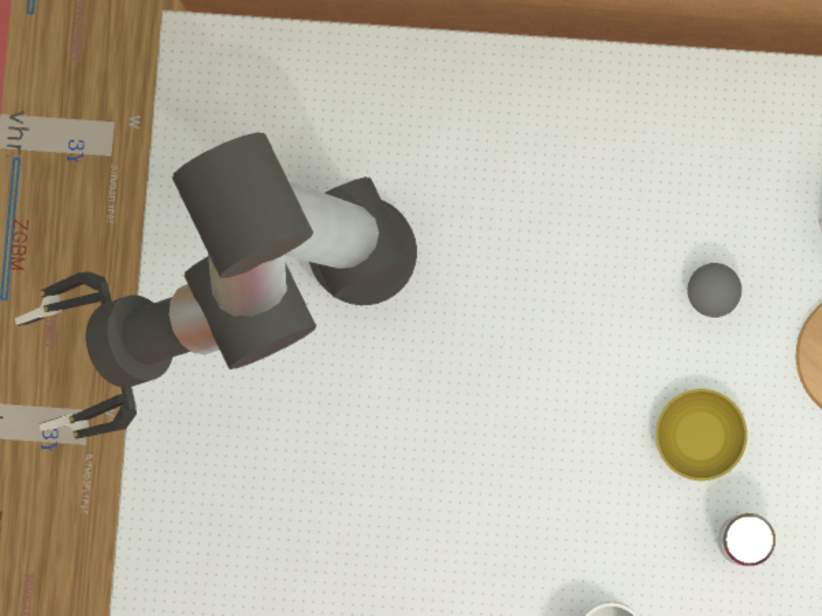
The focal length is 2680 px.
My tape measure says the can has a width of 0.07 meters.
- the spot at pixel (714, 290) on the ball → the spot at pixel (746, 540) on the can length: 0.33 meters.
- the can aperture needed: 0.07 meters.
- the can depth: 3.27 meters.
